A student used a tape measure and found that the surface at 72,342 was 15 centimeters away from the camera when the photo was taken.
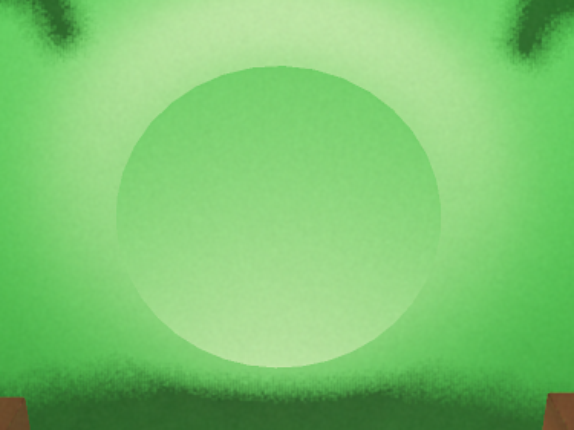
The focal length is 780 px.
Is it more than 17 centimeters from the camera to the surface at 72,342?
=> No.
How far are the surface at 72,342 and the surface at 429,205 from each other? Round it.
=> About 7 centimeters.
